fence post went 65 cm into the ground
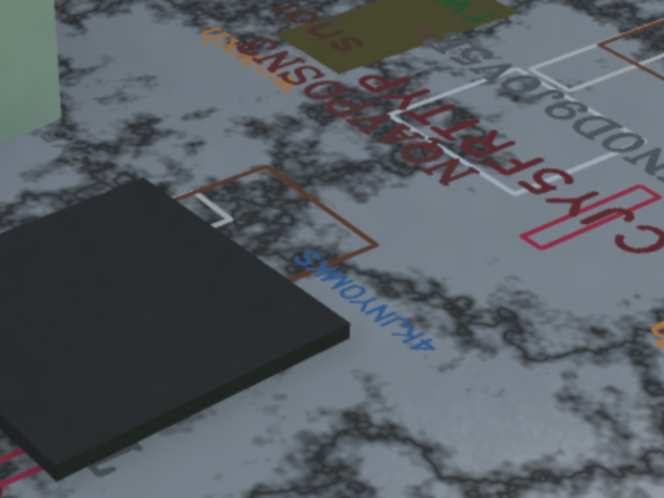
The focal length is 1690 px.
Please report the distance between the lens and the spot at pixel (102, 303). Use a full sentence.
The distance from the camera to the spot at pixel (102, 303) is 38 cm.
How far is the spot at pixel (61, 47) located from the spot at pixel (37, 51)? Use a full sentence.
A string stretched from the spot at pixel (61, 47) to the spot at pixel (37, 51) would measure 5.1 cm.
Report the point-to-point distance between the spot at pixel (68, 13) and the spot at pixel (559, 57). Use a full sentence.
From the spot at pixel (68, 13) to the spot at pixel (559, 57) it is 14.7 cm.
